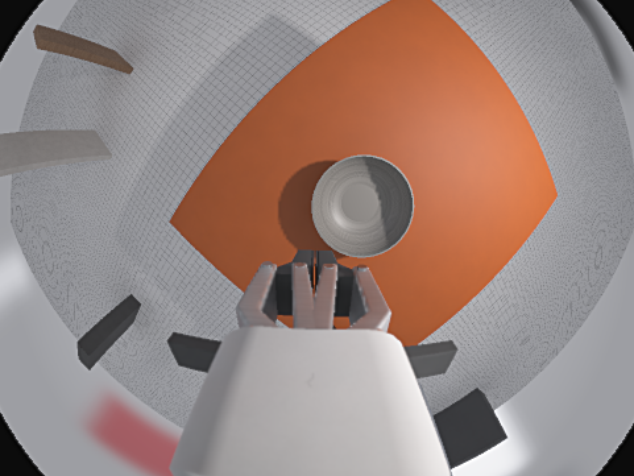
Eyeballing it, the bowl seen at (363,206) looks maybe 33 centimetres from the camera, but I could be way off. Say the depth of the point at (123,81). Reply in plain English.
The point at (123,81) has a depth from the camera of 98 centimetres.
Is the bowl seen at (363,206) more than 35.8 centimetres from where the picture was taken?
yes
